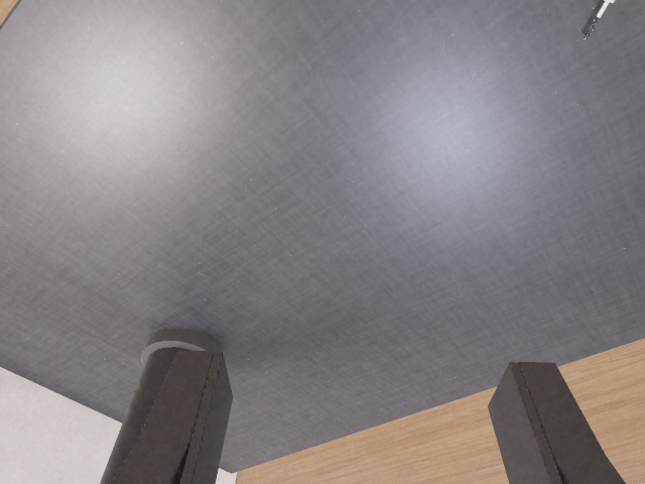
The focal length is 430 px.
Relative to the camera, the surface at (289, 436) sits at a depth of 0.66 metres.
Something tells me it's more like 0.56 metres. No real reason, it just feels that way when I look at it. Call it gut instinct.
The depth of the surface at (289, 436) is 0.66 metres.
